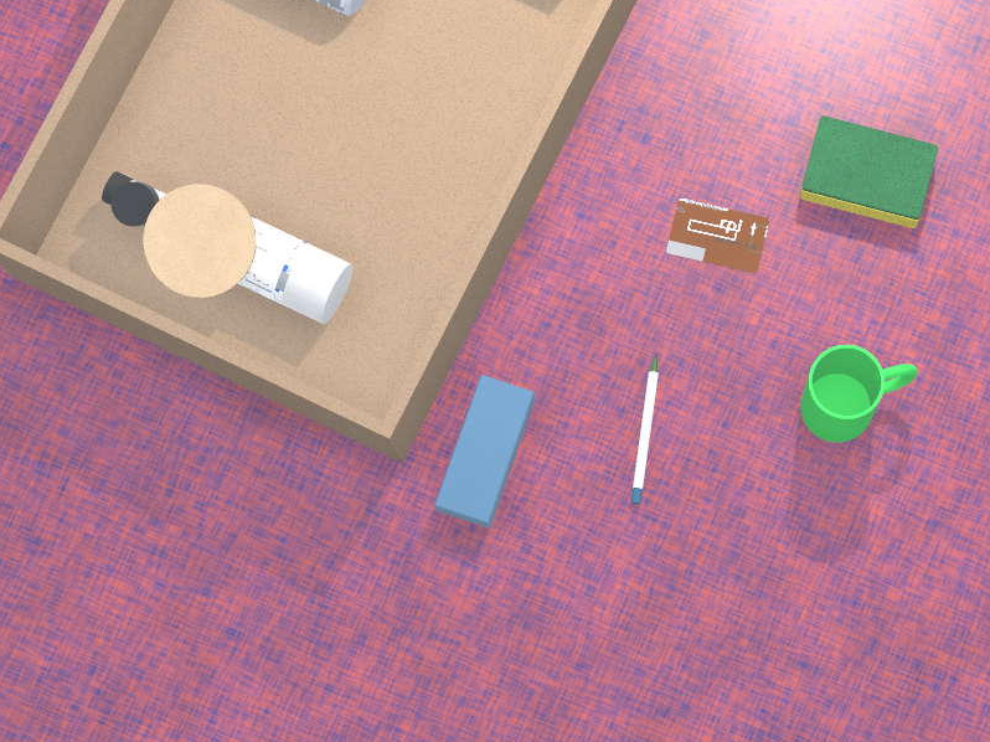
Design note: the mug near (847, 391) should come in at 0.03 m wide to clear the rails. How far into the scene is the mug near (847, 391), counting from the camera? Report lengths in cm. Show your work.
Actual size ≈ 8.8 cm
Endpoints: (808, 427), (875, 358)
Size in pixels = √((875 − 808)² + (427 − 358)²) = 96 px
Focal length ≈ 2540 px
Depth = focal length × actual size / size in pixels = 2540 × 8.8 / 96 = 232.8 cm
